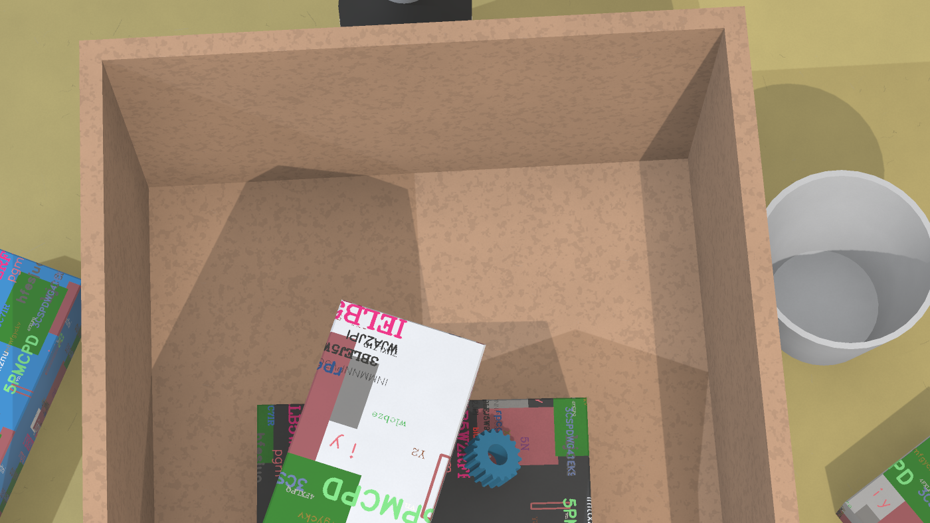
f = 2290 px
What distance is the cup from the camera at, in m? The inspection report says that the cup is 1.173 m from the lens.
1.173 m
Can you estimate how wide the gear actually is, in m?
about 0.028 m
